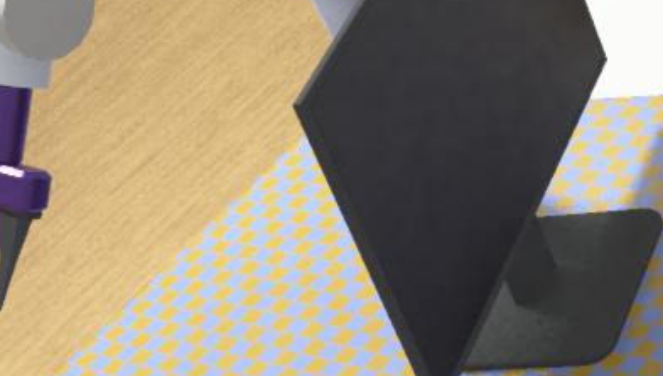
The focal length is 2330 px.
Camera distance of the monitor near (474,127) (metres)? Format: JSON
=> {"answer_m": 2.06}
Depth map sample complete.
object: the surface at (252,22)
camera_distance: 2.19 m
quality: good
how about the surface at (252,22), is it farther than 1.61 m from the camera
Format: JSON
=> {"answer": true}
